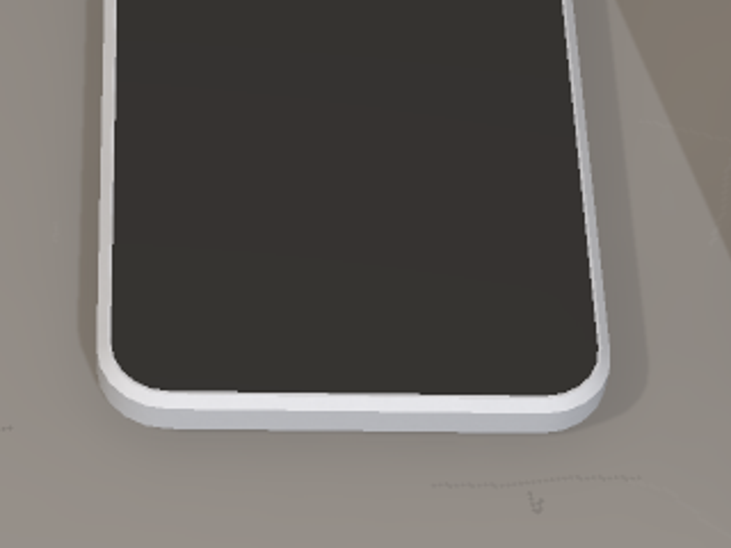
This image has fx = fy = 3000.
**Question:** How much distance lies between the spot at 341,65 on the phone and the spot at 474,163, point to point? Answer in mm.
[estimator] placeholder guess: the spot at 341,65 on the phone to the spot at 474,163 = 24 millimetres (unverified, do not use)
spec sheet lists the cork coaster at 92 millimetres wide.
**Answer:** approx. 27 millimetres

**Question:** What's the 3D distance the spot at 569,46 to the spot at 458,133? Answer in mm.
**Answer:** approx. 26 millimetres

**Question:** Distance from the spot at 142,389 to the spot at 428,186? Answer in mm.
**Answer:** approx. 56 millimetres

